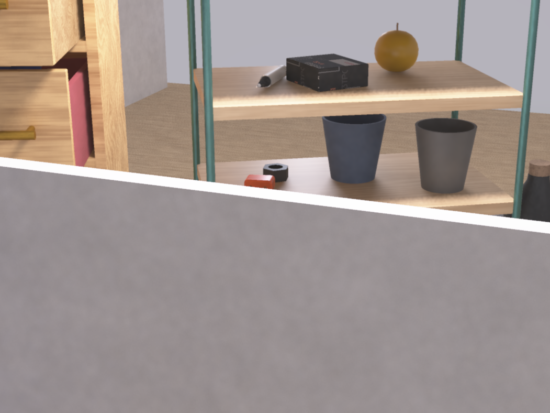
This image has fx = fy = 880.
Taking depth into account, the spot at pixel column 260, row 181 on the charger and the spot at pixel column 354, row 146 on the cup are 13.3cm apart.
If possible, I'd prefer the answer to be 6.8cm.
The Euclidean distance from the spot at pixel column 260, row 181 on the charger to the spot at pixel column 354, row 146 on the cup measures 13.3cm.
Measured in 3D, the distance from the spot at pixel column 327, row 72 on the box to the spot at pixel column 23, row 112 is 36.6cm.
